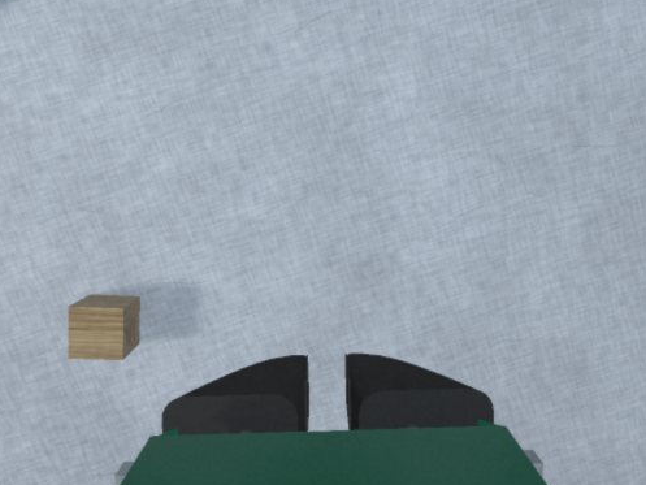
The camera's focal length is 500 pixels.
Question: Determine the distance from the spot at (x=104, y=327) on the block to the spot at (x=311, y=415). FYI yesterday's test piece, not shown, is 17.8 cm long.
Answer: 14.2 cm

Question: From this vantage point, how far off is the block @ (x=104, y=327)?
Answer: 29 cm

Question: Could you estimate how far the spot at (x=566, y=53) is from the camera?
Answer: 31.3 cm

